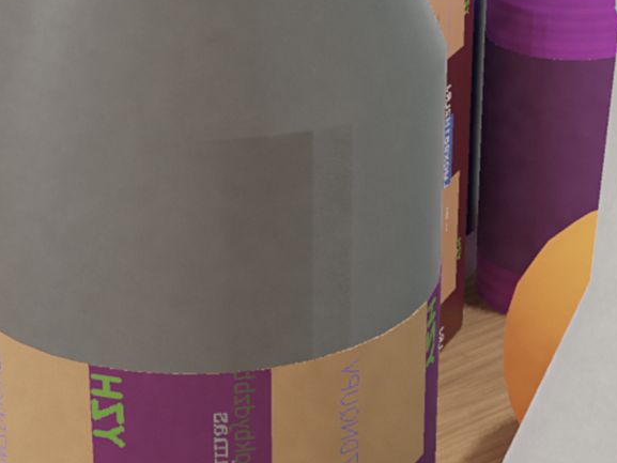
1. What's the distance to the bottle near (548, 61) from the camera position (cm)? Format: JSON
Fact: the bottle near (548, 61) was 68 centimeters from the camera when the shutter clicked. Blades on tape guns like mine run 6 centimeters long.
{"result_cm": 68}
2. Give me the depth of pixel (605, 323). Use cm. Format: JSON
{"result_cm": 29}
